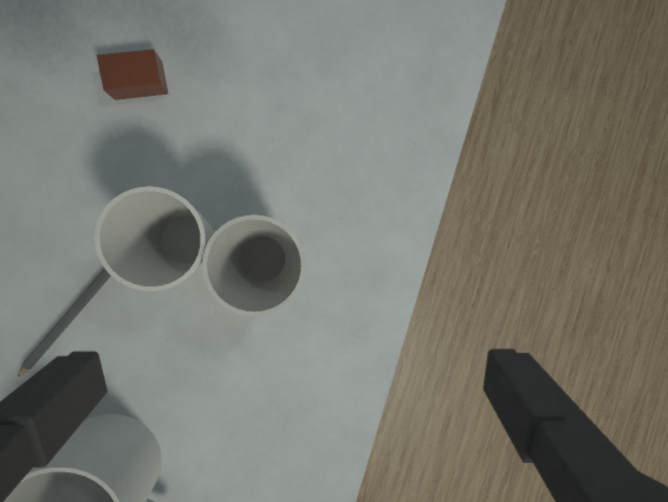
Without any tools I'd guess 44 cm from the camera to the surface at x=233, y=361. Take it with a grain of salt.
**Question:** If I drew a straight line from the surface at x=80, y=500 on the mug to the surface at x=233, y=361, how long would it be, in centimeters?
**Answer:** Straight-line distance, the surface at x=80, y=500 on the mug to the surface at x=233, y=361: 17.6 centimeters.

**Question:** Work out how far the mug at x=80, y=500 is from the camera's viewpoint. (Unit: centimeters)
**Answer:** The mug at x=80, y=500 is at a depth of 34.6 centimeters.

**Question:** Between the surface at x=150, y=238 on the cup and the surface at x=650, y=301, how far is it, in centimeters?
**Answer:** As the crow flies, the surface at x=150, y=238 on the cup to the surface at x=650, y=301 is 144.7 centimeters.

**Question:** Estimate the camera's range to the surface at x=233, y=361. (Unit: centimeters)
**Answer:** The camera sees the surface at x=233, y=361 at a depth of 36.4 centimeters.

